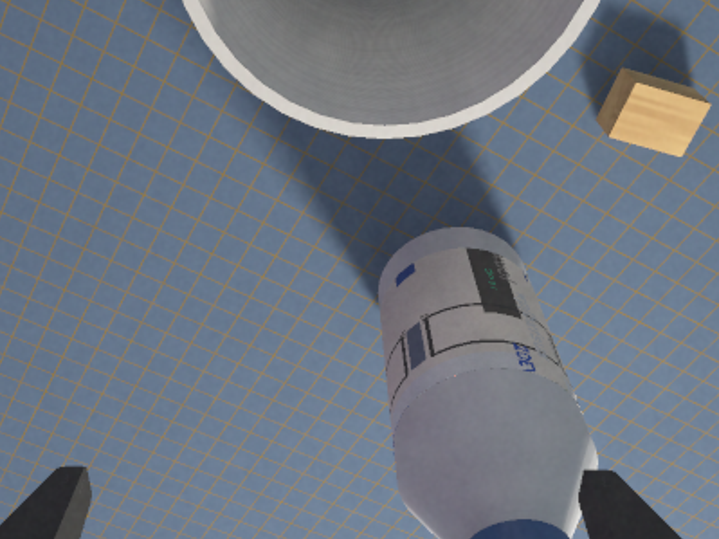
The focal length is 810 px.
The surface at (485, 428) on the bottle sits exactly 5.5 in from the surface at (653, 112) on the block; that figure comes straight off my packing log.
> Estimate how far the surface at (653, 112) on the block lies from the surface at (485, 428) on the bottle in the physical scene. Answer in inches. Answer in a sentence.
A string stretched from the surface at (485, 428) on the bottle to the surface at (653, 112) on the block would measure 5.5 in.
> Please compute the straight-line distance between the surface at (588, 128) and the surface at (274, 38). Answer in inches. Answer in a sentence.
The 3D distance between the surface at (588, 128) and the surface at (274, 38) comes to 6.6 in.
